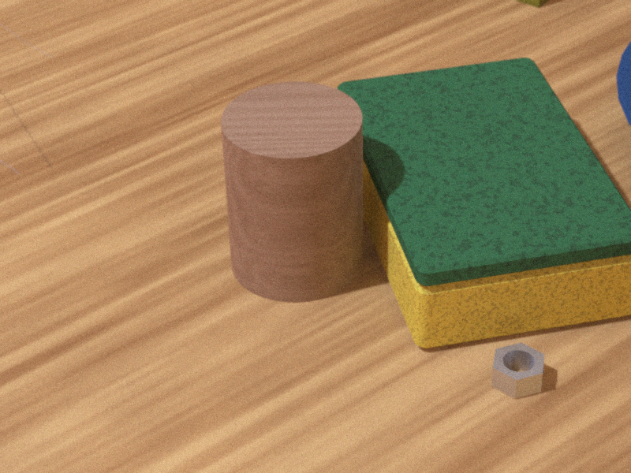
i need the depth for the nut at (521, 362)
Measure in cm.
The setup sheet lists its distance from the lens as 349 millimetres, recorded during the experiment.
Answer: 34.9
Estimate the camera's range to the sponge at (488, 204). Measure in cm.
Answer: 36
